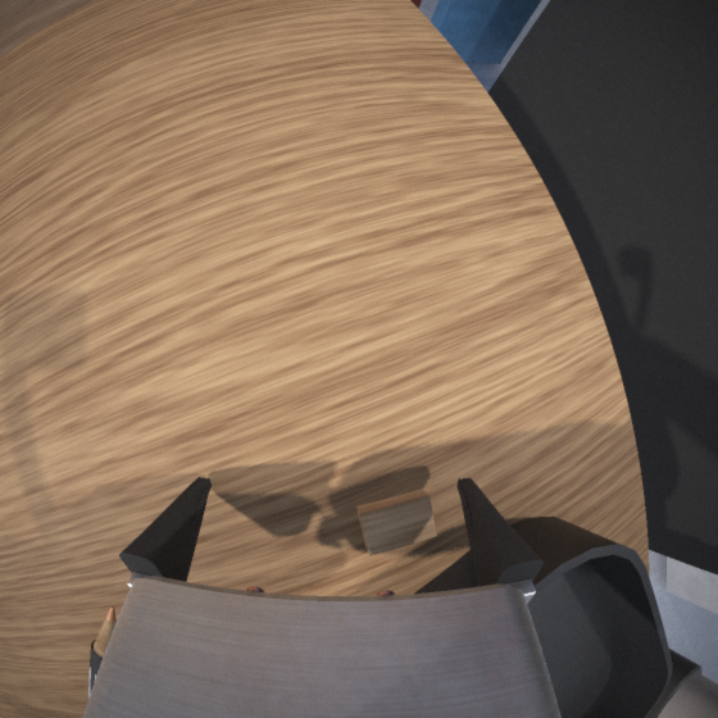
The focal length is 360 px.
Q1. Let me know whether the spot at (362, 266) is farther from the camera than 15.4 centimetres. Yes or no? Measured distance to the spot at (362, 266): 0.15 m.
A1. no

